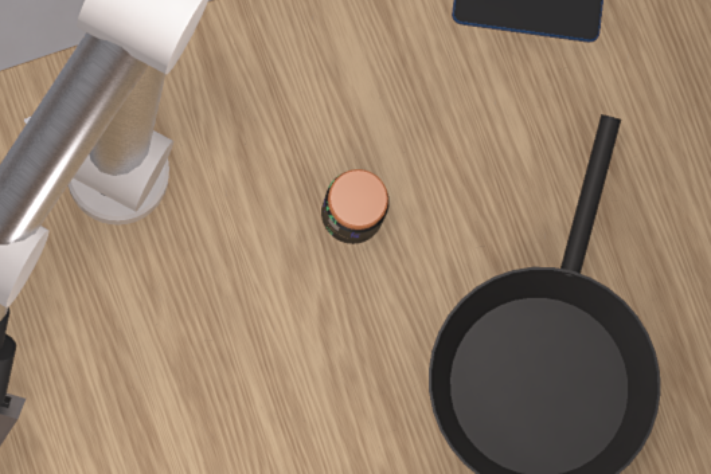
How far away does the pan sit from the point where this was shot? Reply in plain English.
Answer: About 2.86 meters from the camera.
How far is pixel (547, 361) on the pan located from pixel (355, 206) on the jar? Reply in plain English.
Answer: 0.27 meters or so.
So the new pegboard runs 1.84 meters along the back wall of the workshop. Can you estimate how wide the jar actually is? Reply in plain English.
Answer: 0.06 meters, roughly.
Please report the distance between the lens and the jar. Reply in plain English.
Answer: Around 2.8 meters.
